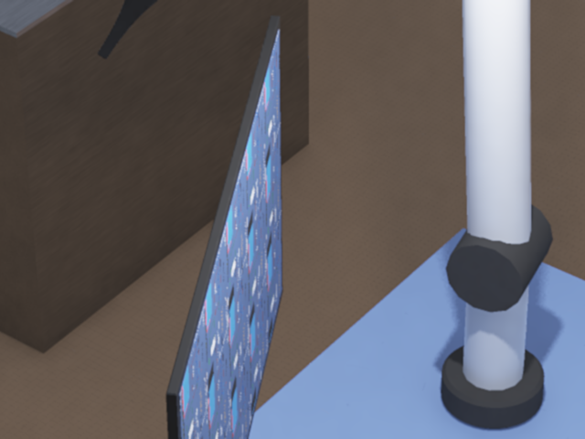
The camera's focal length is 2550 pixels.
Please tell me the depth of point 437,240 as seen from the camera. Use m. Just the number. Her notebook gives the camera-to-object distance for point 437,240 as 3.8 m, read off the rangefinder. 3.8
